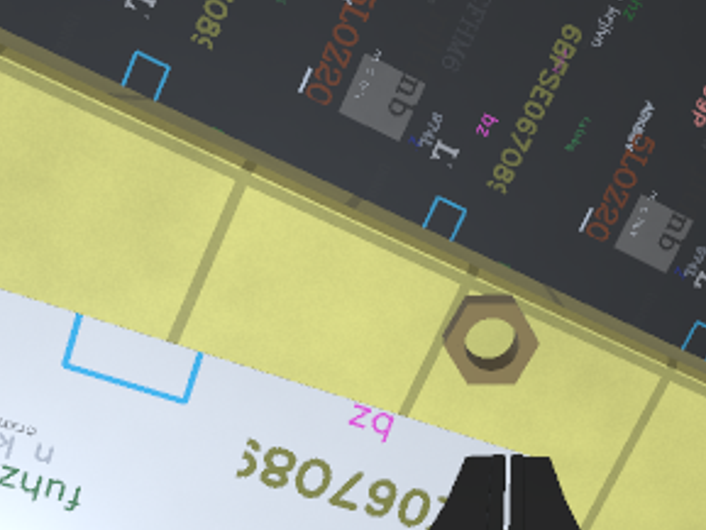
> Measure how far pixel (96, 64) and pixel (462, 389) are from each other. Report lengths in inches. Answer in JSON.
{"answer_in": 28.2}
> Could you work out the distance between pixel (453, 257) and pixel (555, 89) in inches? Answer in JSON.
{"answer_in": 25.5}
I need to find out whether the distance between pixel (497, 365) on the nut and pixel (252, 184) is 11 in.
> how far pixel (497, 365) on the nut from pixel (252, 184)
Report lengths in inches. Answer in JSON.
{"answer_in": 2.7}
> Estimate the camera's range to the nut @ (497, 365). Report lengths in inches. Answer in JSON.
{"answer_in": 7.3}
